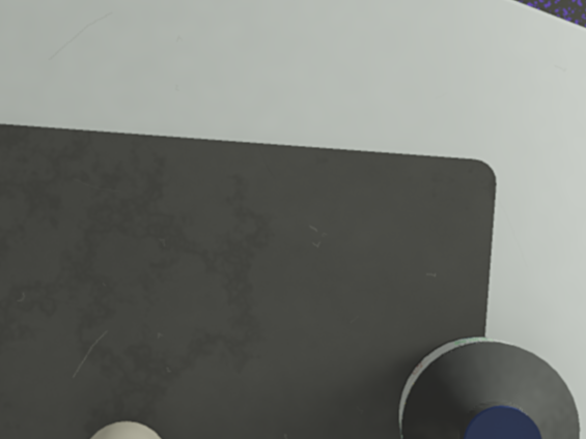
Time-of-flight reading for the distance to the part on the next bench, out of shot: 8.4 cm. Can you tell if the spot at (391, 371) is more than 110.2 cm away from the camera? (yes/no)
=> Yes
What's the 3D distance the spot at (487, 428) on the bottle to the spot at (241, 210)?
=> 33.4 cm
